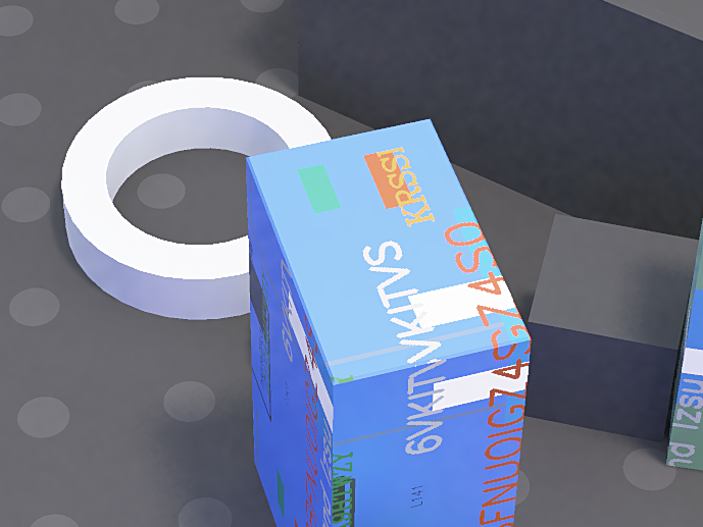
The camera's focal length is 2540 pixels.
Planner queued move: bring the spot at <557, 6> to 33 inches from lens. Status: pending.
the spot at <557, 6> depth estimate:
38 inches.
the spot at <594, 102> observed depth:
39 inches.
